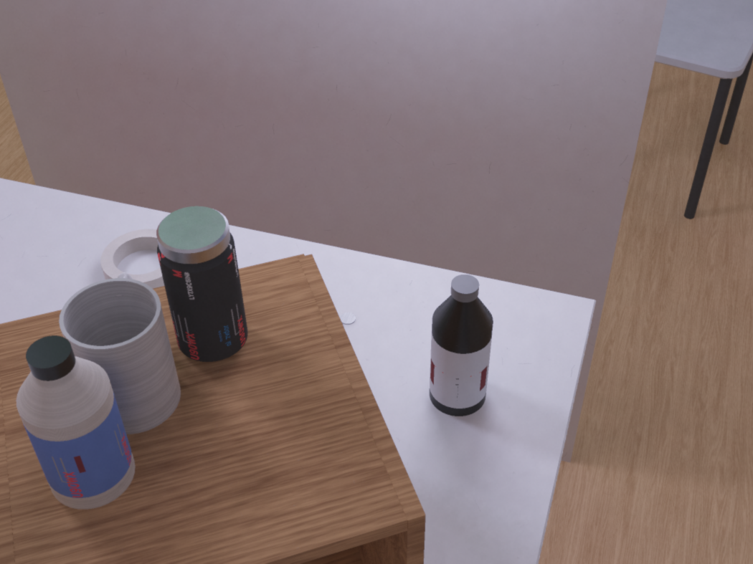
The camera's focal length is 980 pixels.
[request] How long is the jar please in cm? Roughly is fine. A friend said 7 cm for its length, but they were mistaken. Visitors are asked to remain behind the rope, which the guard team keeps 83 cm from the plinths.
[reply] 14
